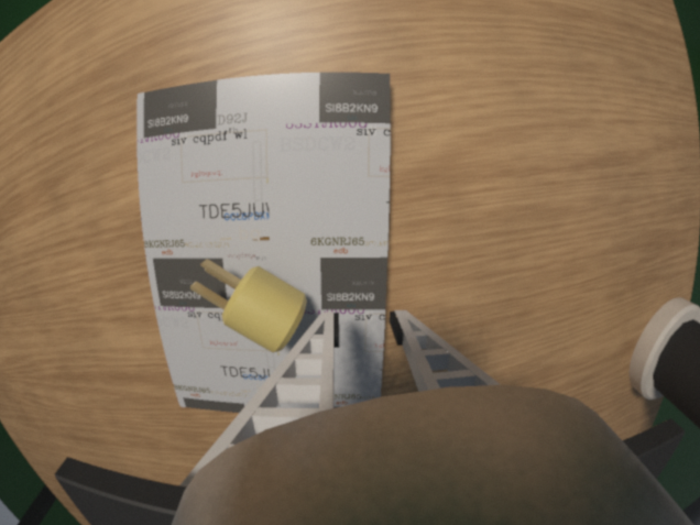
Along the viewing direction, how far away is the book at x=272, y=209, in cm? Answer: Around 15.6cm.
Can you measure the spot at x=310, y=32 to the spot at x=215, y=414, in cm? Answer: Close to 23.5cm.
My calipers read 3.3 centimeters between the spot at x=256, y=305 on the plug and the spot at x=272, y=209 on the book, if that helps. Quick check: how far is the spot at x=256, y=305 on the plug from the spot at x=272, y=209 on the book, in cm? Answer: It's 3.3cm.
